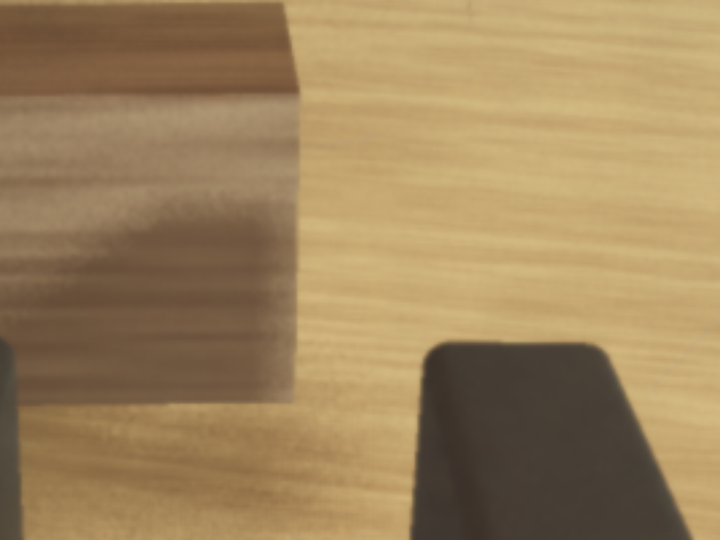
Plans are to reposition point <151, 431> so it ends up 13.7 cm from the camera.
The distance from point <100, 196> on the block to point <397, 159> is 4 cm.
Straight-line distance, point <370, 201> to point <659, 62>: 3.2 cm.
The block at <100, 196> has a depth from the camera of 12.5 cm.
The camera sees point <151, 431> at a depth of 16.6 cm.
